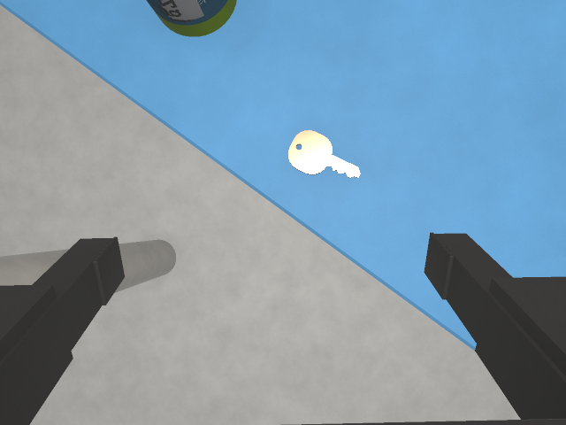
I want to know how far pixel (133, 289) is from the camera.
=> 96.3 cm.
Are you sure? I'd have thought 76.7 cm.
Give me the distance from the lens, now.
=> 96.3 cm.
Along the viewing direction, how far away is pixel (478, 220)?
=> 23.8 cm.
